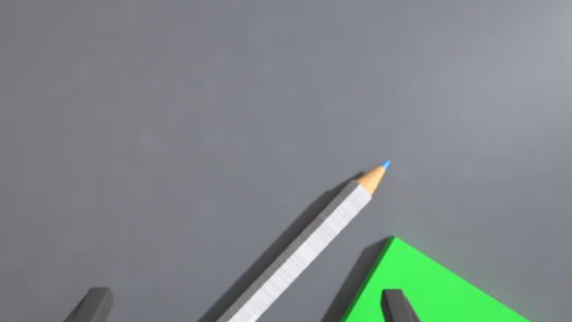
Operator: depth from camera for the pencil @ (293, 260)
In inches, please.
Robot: About 5.9 inches from the camera.
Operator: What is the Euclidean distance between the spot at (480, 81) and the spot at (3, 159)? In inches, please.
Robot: Around 7.2 inches, point to point.
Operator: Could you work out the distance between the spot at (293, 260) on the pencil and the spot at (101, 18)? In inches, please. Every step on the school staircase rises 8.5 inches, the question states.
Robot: Somewhere around 4.5 inches.
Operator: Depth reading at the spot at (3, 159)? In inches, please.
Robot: Depth: 6.1 inches.
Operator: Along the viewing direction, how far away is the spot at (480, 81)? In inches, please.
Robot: Somewhere near 6.5 inches.
